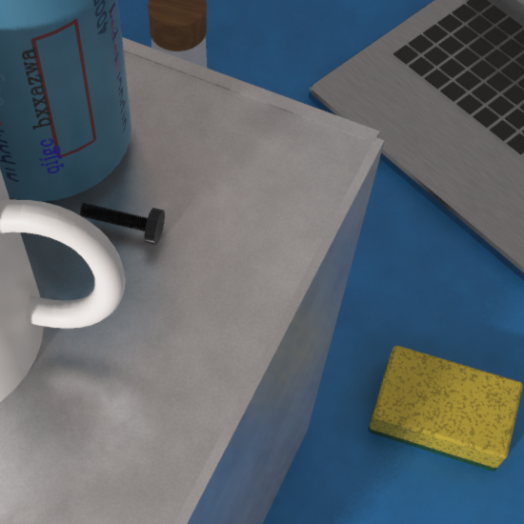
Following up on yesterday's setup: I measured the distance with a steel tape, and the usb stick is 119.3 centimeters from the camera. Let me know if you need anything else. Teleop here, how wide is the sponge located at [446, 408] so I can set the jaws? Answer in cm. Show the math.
Distance ≈ 67.4 cm
Endpoints: (434, 451), (460, 364)
Size in pixels = √((460 - 434)² + (451 - 364)²) = 91 px
Focal length ≈ 930 px
Actual size = distance × size in pixels / focal length = 67.4 × 91 / 930 = 6.6 cm
